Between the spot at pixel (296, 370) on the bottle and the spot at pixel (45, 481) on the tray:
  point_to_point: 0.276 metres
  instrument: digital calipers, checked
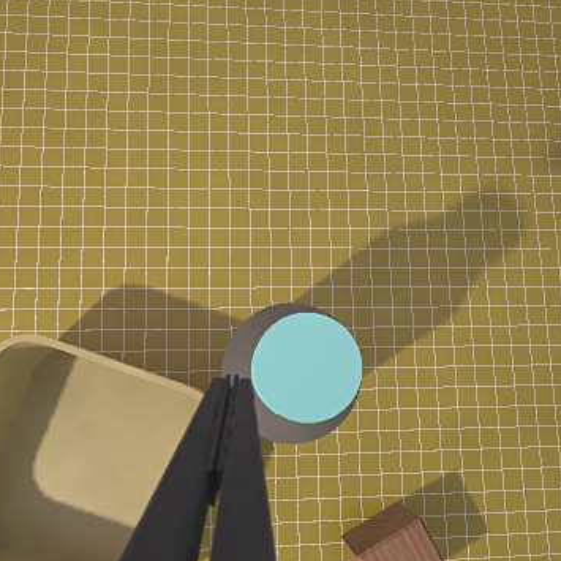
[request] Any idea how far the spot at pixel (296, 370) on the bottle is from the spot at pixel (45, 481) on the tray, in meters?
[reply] 0.276 metres.
